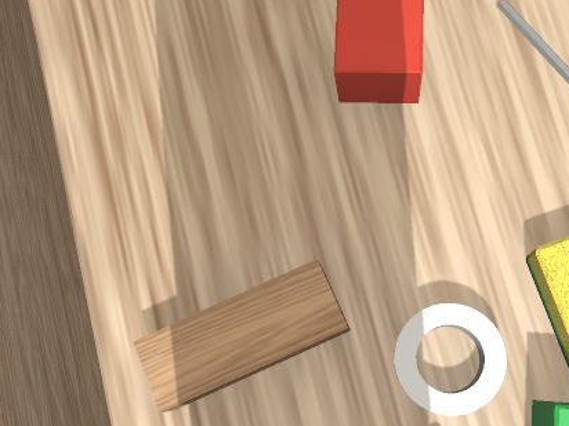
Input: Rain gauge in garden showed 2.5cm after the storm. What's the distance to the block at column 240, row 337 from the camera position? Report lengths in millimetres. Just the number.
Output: 343
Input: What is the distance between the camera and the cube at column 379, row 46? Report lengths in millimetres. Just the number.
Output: 346
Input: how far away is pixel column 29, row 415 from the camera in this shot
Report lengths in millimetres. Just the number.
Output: 1008
